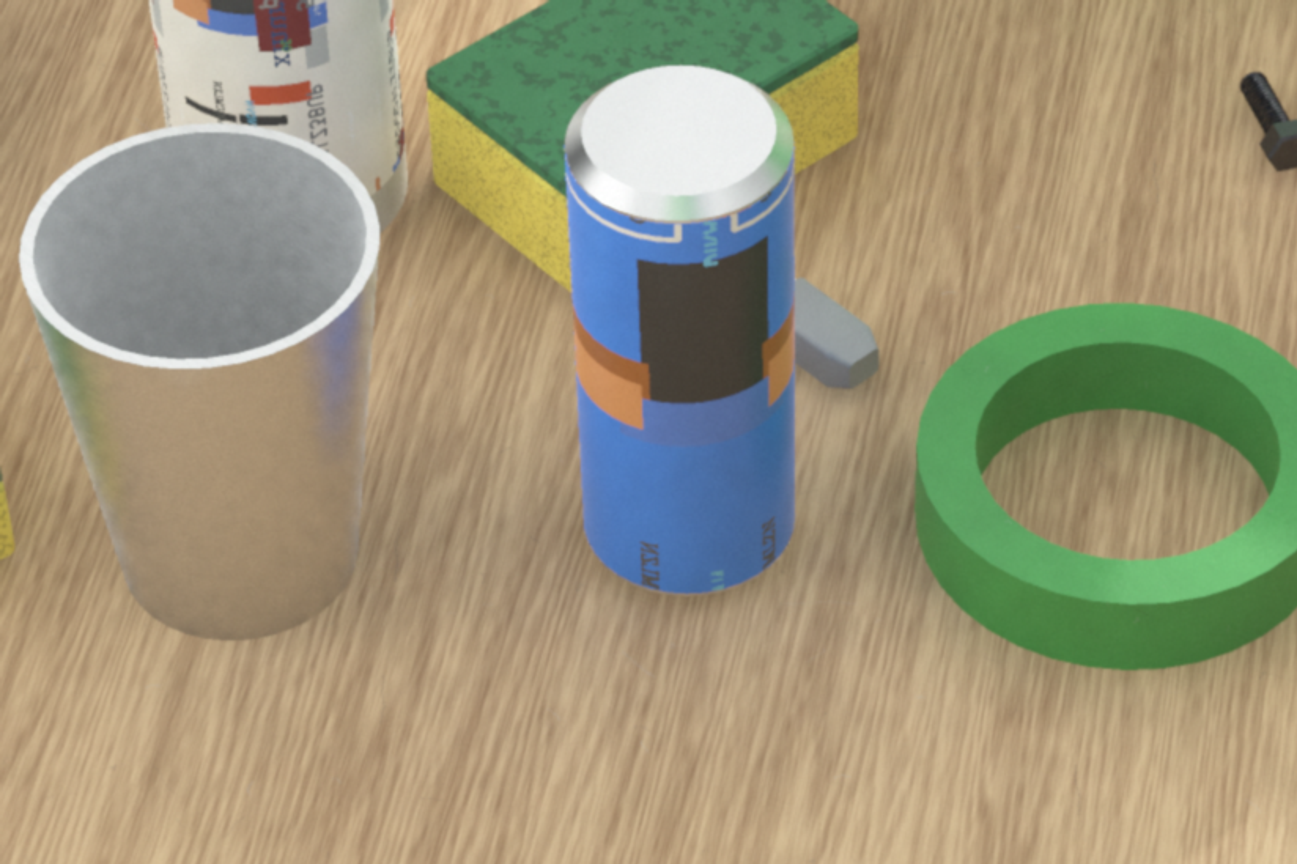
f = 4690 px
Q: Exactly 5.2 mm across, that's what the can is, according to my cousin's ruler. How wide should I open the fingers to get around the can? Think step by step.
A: 5.2 mm can't be right, so I'll go by the picture.
Distance from the camera ≈ 111.3 cm
Endpoints: (575, 331), (794, 331)
Apparent size = 794 - 575 = 219 px
Real size = distance from the camera · apparent size / focal length = 111.3 · 219 / 4690 = 5.2 cm
